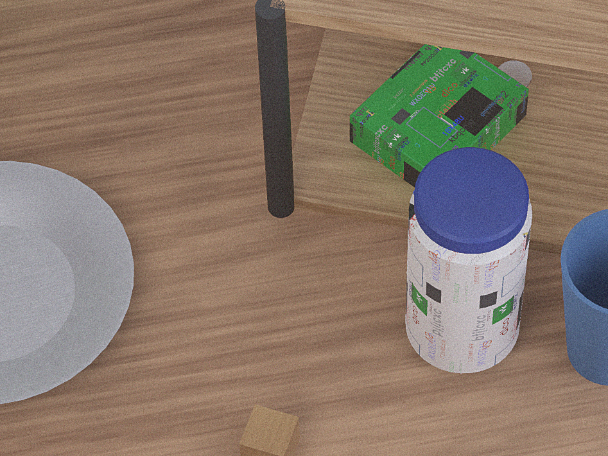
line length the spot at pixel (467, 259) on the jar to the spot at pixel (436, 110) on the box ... 0.19 m
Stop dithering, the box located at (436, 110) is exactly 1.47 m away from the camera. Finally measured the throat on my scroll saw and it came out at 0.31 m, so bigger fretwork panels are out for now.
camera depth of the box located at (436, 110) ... 1.47 m
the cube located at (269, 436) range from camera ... 1.36 m
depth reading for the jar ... 1.3 m
